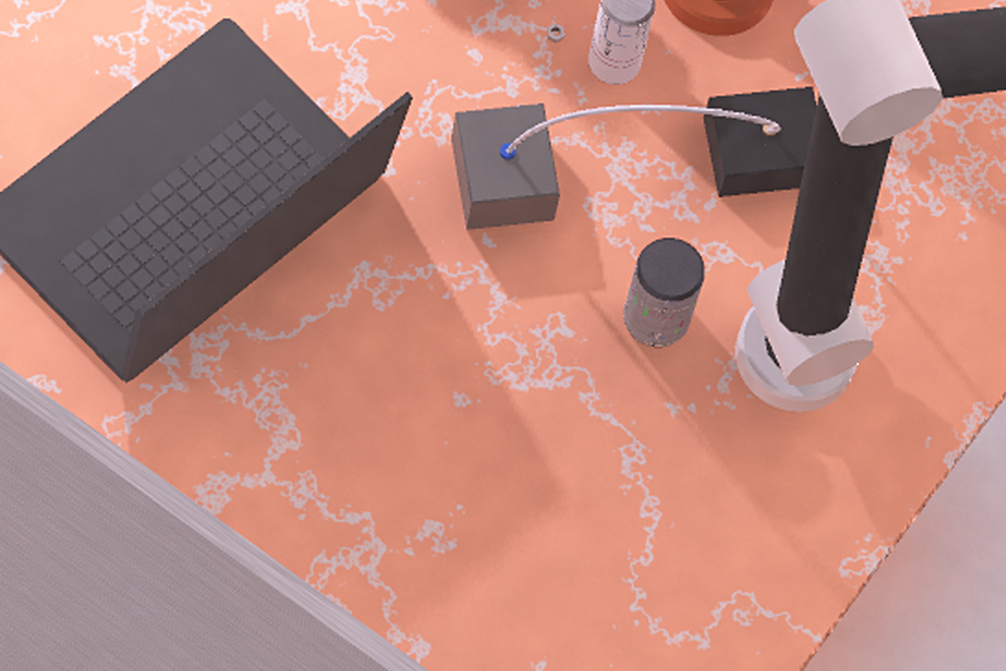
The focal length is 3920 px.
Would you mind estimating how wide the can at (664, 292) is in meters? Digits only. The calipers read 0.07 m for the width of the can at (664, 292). 0.07
